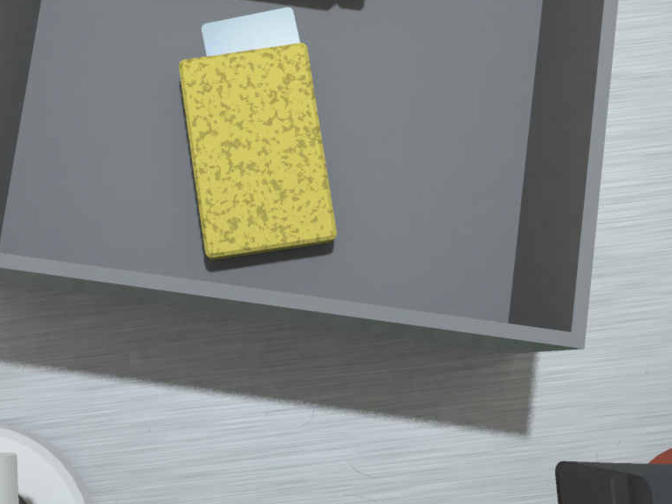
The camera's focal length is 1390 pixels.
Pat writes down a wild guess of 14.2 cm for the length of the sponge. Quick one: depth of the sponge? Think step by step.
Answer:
Actual span ≈ 11.1 cm
Edges: (243, 51), (272, 251)
Span in the image = √((272 − 243)² + (251 − 51)²) = 202 px
Depth = focal length × actual span ÷ span in the image = 1390 × 11.1 ÷ 202 = 76.4 cm
